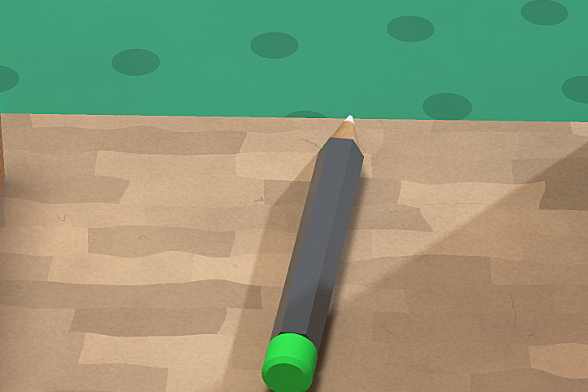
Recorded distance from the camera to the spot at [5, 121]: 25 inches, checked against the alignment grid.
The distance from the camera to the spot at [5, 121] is 25 inches.
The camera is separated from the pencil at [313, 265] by 23 inches.
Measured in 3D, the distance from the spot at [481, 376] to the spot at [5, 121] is 5 inches.
